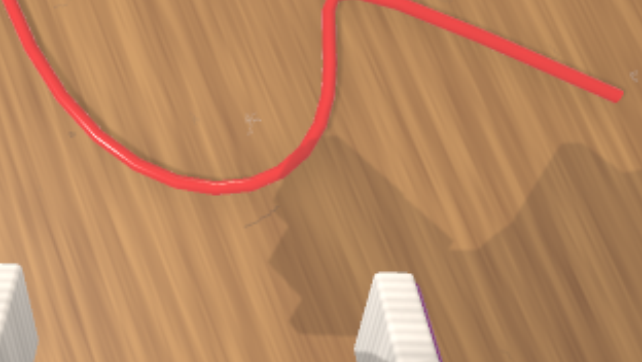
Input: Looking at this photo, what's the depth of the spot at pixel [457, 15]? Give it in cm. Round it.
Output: 20
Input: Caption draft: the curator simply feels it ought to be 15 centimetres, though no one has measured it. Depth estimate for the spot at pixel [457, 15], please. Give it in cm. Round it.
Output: 20
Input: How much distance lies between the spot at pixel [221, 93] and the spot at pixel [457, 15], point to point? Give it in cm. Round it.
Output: 7
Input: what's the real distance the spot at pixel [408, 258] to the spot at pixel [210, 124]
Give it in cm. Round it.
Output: 7
